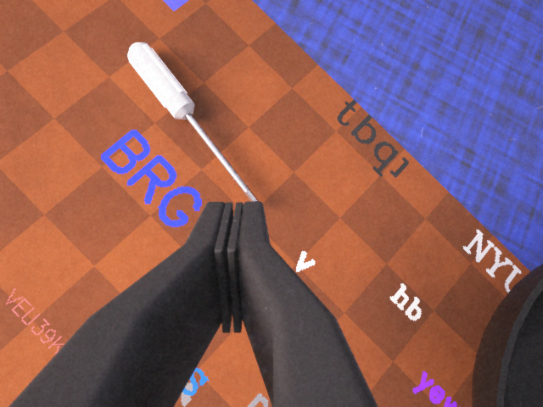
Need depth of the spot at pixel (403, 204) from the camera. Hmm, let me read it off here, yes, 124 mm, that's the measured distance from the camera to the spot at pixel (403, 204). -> 124 mm
